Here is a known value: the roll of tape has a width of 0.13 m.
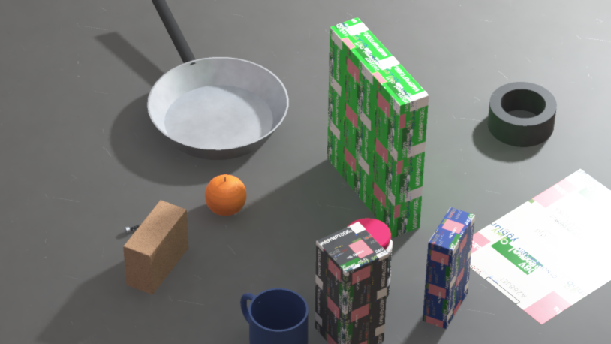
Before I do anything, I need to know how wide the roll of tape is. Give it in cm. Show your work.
Real size = 13.0 cm (given)
No estimate is needed, so the answer is 13.0 cm.
